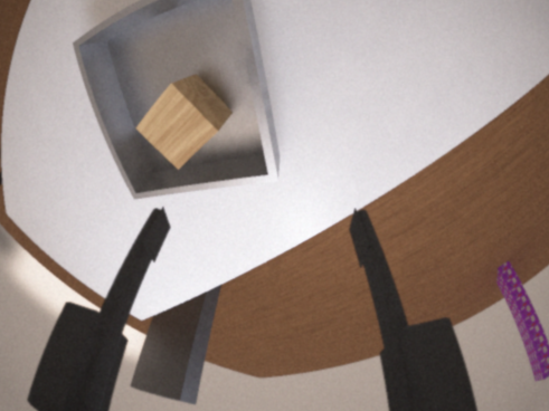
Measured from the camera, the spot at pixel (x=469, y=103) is 19 cm away.
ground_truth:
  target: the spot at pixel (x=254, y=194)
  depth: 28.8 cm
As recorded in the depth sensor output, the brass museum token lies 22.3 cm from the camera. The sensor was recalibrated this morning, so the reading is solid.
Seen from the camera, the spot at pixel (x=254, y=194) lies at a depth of 28.8 cm.
